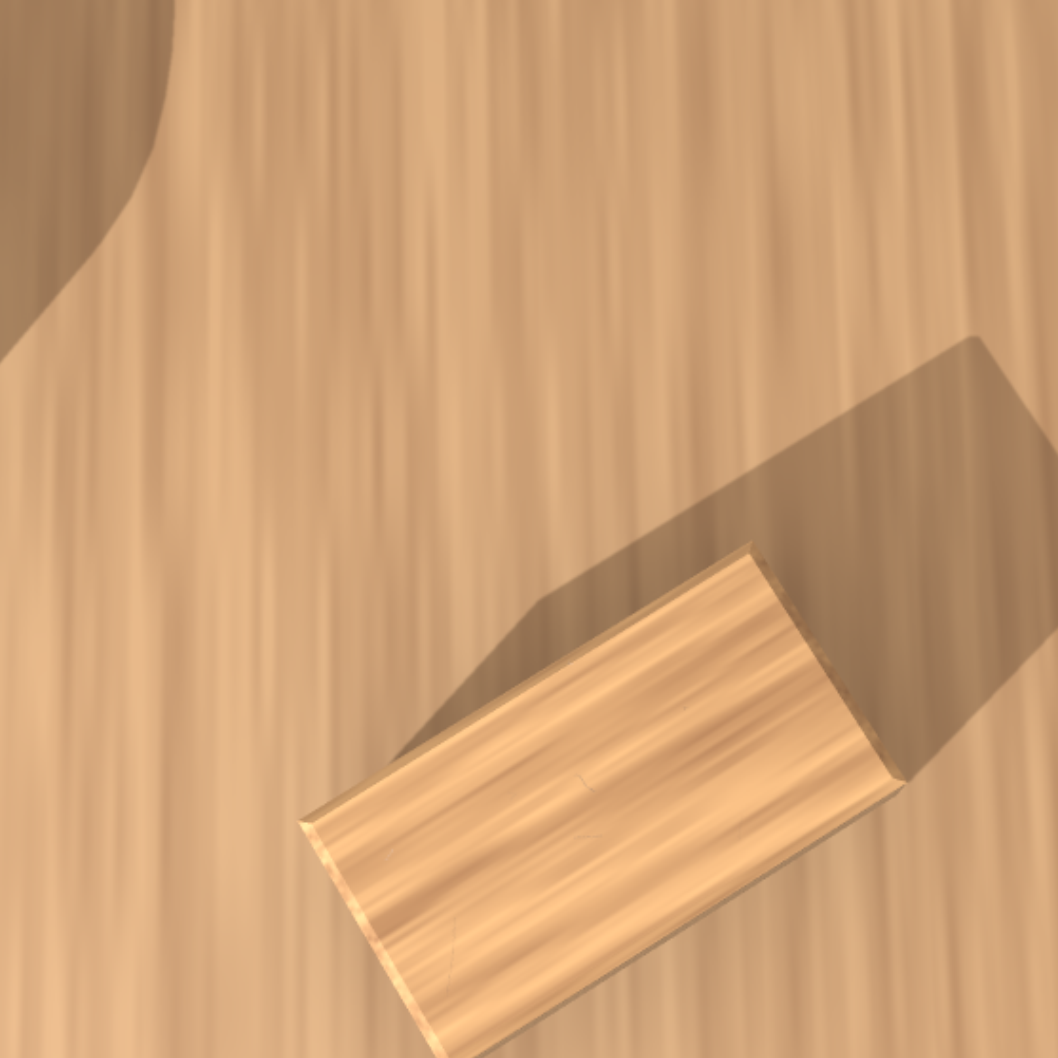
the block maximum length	67mm
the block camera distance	312mm
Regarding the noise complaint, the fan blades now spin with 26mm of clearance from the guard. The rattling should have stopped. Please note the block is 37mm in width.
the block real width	37mm
